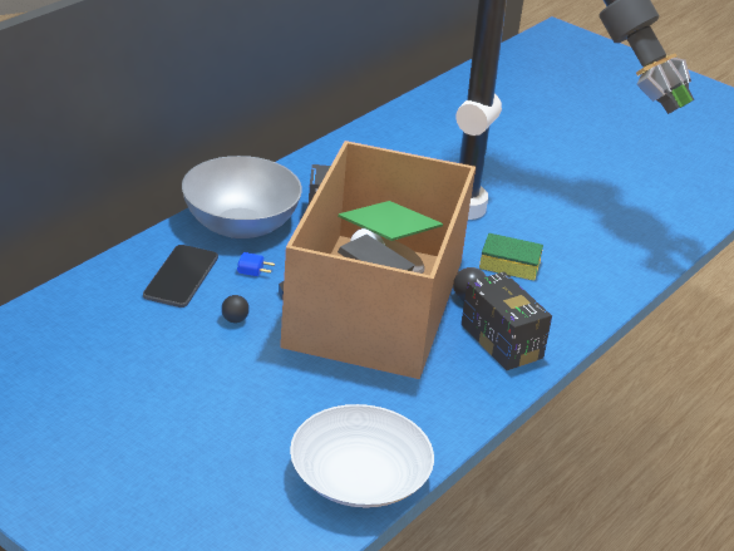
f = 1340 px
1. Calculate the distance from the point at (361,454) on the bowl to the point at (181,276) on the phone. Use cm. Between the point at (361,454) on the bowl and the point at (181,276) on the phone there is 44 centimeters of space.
44 centimeters
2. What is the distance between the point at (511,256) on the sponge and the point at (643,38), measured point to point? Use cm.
approximately 37 centimeters
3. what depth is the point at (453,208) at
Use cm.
approximately 201 centimeters
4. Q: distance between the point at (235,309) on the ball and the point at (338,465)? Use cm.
approximately 31 centimeters
